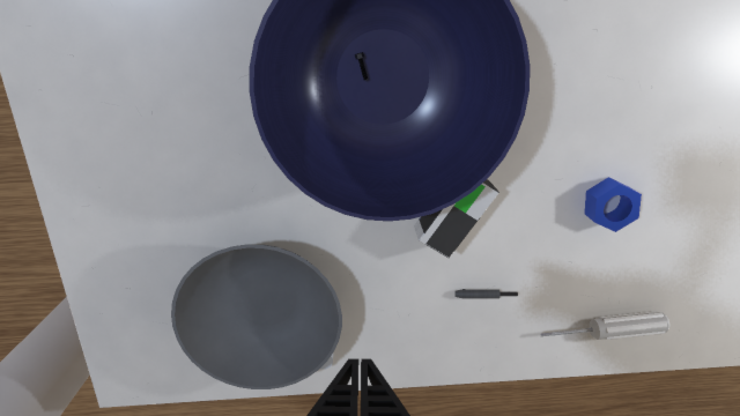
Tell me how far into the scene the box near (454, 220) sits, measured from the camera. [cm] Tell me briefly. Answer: It's roughly 41.3 cm from the lens.
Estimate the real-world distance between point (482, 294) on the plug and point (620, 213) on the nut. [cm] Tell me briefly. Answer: Roughly 14 cm.
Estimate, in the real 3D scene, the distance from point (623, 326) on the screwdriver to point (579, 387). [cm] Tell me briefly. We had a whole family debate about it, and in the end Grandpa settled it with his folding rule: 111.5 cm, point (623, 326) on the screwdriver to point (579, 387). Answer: It comes to 111.5 cm.
